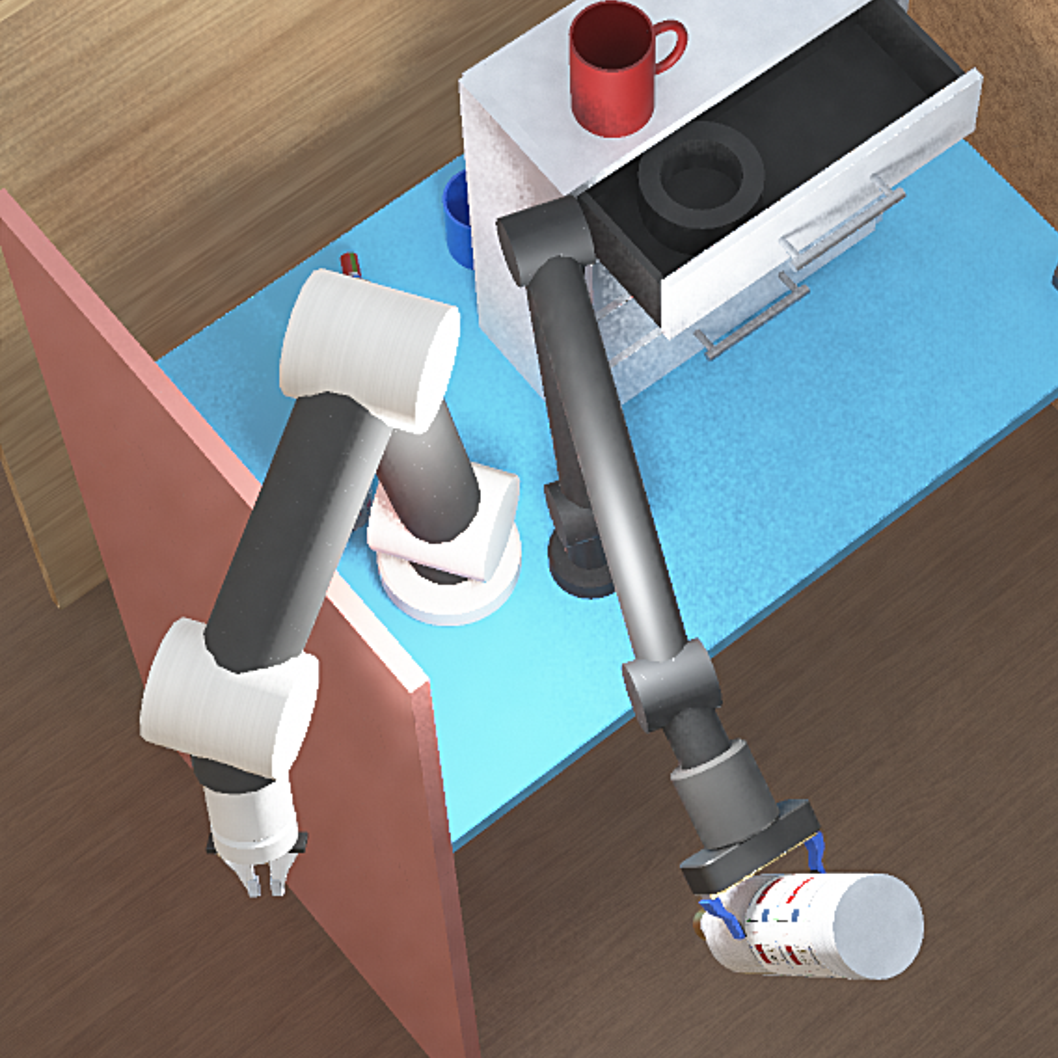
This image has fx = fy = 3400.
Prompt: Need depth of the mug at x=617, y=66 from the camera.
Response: 3.1 m.

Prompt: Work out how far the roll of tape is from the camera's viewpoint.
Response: 3.1 m.

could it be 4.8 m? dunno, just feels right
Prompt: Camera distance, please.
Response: 3.1 m.

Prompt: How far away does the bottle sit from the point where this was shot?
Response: 2.8 m.

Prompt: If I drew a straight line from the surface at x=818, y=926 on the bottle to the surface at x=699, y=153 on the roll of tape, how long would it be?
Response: 0.8 m.

